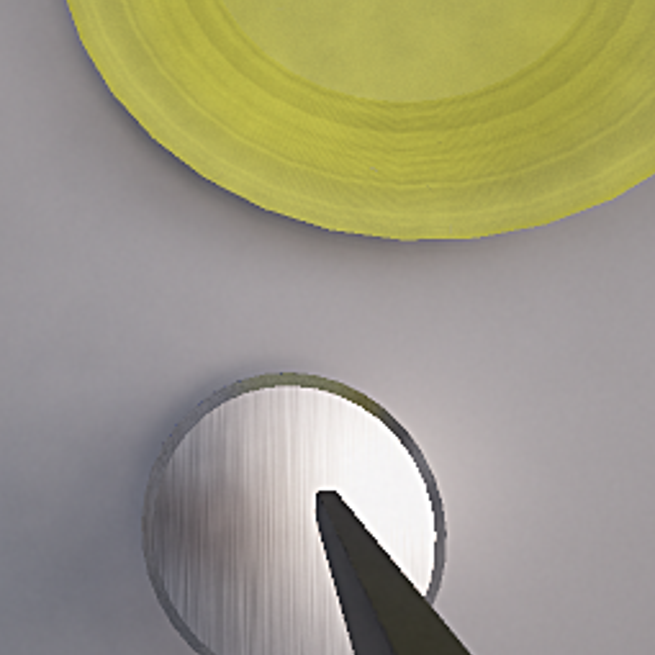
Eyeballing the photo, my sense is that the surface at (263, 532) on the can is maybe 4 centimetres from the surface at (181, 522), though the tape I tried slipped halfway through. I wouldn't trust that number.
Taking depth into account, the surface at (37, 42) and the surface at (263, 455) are 18 centimetres apart.
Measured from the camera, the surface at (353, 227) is 23 centimetres away.
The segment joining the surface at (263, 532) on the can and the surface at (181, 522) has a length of 2 centimetres.
